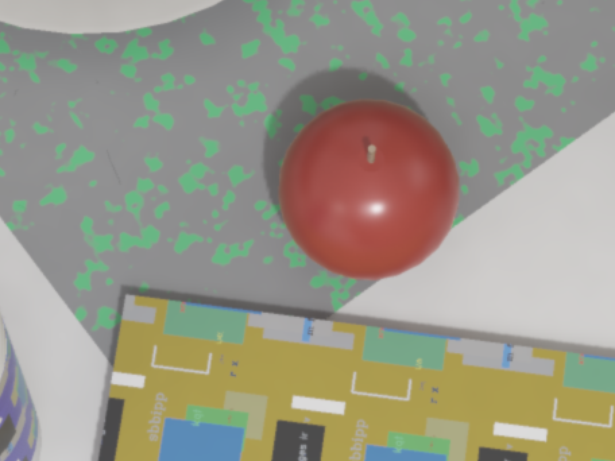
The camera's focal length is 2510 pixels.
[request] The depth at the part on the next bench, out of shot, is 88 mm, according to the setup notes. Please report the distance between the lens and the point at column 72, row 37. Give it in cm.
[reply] 92.4
